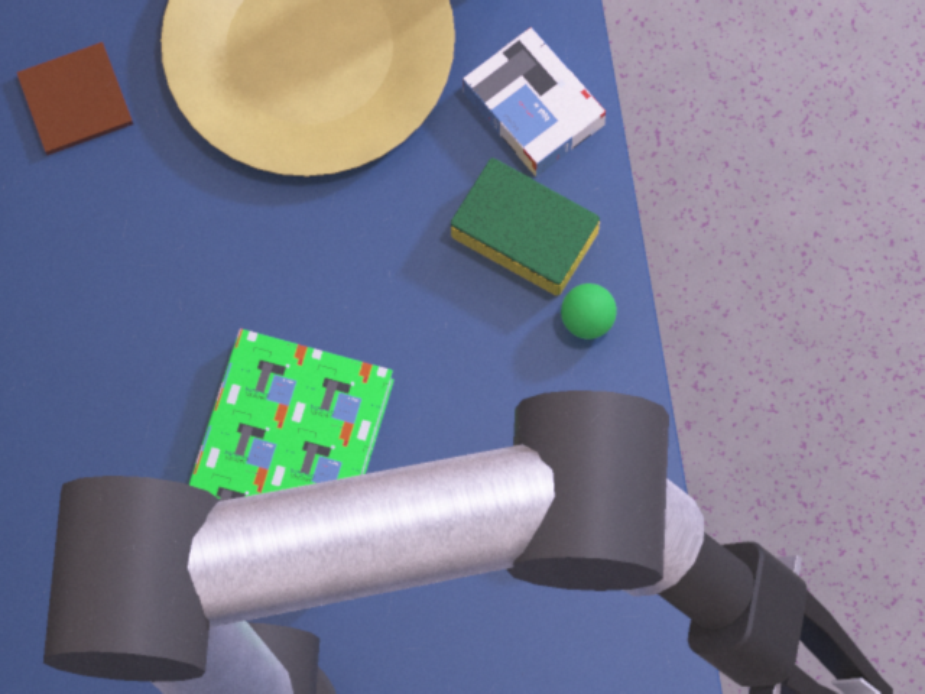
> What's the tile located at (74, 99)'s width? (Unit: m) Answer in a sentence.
The width across the tile located at (74, 99) works out to 0.07 m.
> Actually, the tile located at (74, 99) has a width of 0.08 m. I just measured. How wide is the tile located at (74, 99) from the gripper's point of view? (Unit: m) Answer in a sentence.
The width of the tile located at (74, 99) is 0.08 m.
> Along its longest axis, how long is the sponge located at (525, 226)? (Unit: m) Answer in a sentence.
Along its longest axis, the sponge located at (525, 226) measures 0.11 m.
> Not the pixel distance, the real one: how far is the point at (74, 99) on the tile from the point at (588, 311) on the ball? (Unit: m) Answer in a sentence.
The segment joining the point at (74, 99) on the tile and the point at (588, 311) on the ball has a length of 0.51 m.
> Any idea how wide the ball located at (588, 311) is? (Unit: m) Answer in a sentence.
In reality, the ball located at (588, 311) is 0.05 m wide.
